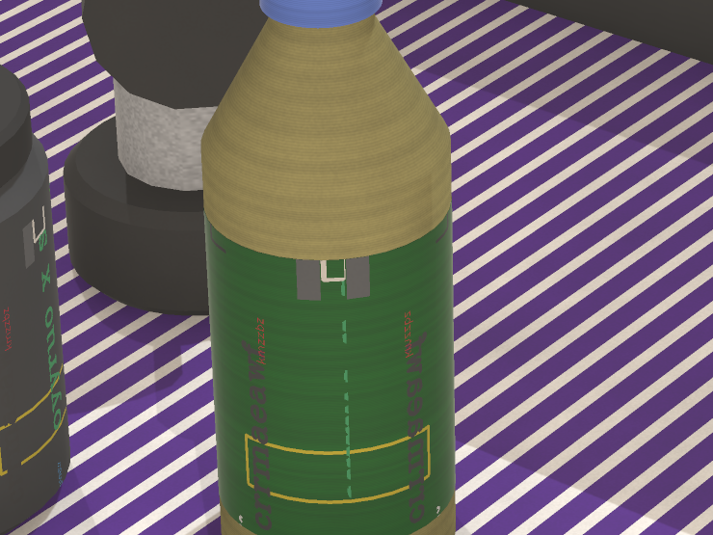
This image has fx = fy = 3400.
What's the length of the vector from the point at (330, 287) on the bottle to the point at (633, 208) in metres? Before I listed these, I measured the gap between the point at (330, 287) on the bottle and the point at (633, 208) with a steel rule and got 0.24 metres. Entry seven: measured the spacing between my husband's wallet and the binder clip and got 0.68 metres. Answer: 0.24 metres
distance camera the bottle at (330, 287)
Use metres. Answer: 0.825 metres
